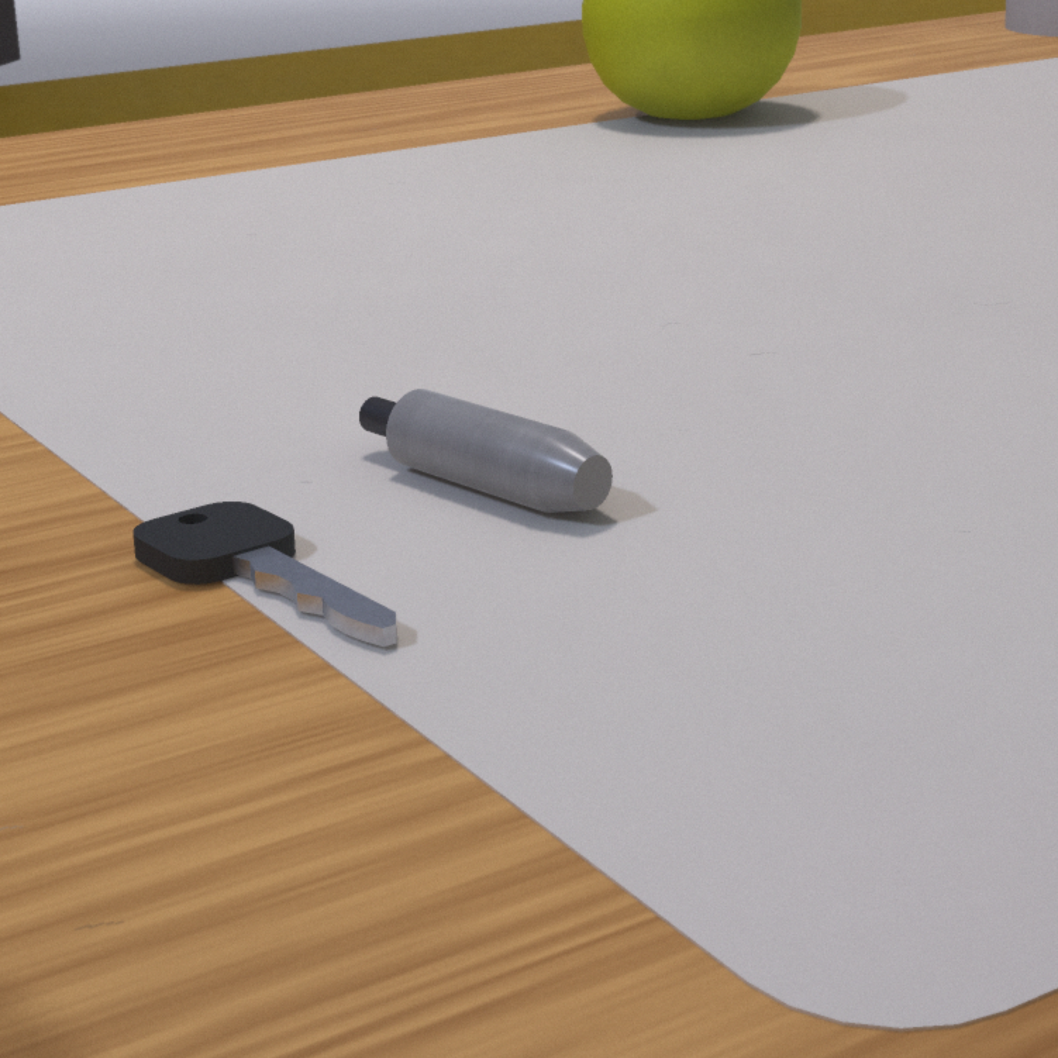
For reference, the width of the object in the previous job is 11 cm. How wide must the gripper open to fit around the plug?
1.2 cm.
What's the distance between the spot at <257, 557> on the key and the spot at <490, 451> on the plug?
3.9 cm.
